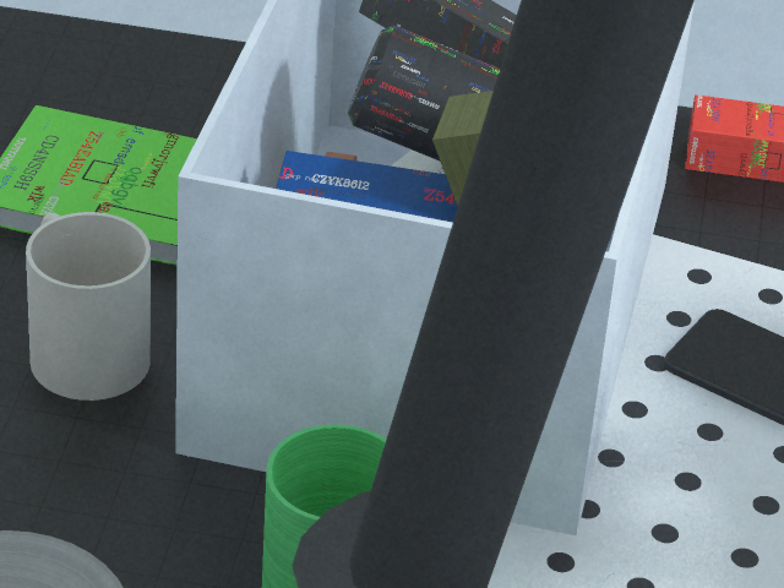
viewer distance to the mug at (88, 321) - 1.63 metres
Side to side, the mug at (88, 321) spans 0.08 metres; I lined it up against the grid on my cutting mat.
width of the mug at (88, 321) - 0.08 metres
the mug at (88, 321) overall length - 0.13 metres
